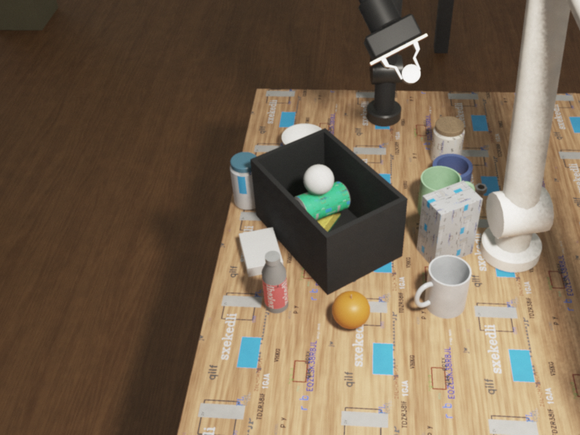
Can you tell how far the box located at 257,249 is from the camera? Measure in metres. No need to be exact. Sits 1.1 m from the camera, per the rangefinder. That's given as 1.1 m.
